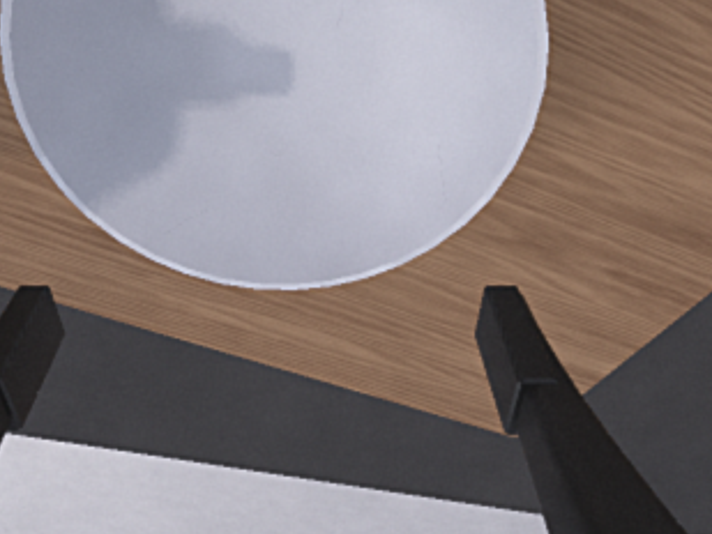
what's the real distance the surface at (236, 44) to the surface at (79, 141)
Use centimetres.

6.7 centimetres

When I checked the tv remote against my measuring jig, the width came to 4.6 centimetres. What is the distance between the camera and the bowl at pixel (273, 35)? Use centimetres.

20.8 centimetres

